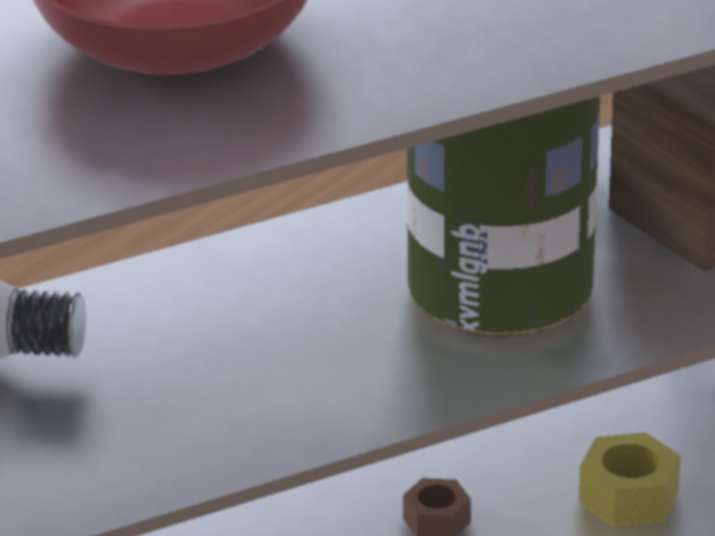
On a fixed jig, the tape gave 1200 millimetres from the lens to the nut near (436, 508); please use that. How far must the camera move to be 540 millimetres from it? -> That would be 660 millimetres.
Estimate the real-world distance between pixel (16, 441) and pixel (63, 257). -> It comes to 360 millimetres.
